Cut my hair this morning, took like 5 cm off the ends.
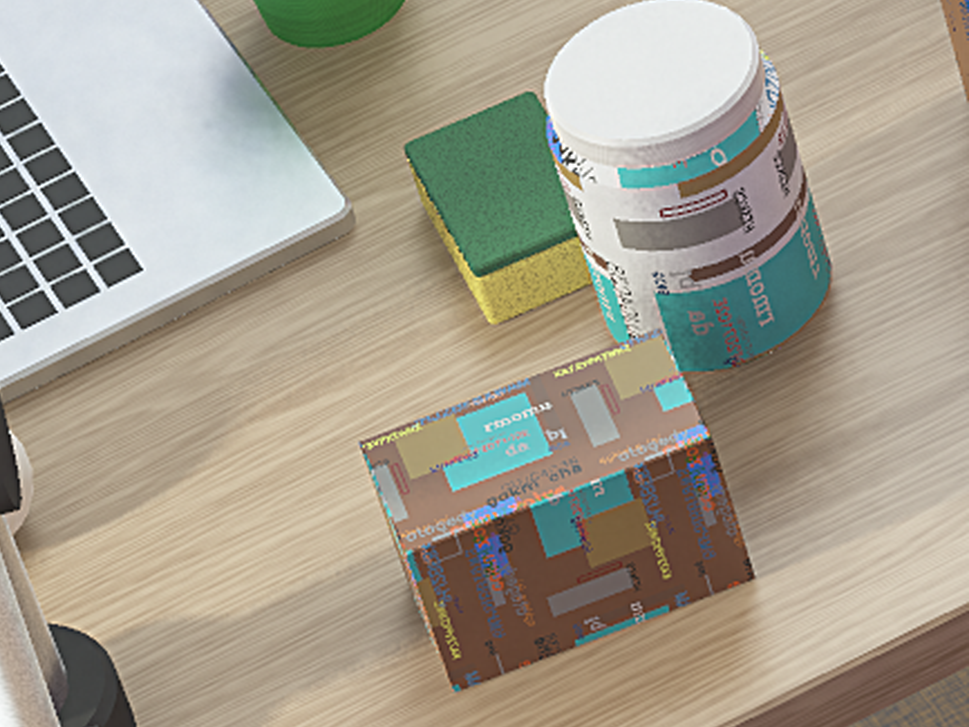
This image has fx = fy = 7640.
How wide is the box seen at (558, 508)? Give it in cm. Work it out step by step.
Depth: about 276.9 cm
Edge pixels: (403, 568), (714, 450)
Size in pixels = sqrt((714 - 403)^2 + (568 - 450)^2) = 333 px
Actual size = depth * size in pixels / focal length = 276.9 * 333 / 7640 = 12.1 cm
